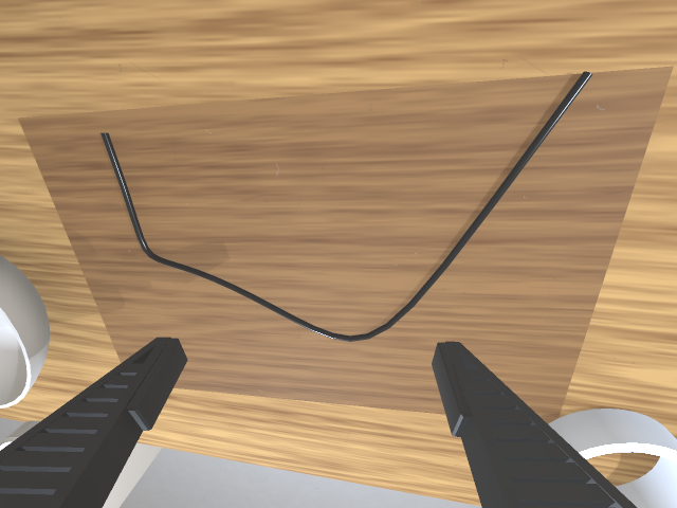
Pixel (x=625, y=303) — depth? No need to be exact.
7 inches.
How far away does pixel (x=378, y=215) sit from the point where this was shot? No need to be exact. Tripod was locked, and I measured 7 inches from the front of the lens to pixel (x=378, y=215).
7 inches.
